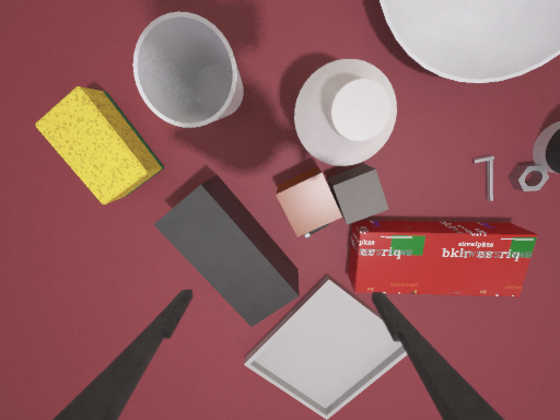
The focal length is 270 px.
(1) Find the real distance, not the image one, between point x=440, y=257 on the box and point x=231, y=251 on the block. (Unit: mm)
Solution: 213mm
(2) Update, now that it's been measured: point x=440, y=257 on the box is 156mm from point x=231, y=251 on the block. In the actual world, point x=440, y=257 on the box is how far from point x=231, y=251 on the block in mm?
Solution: 156mm
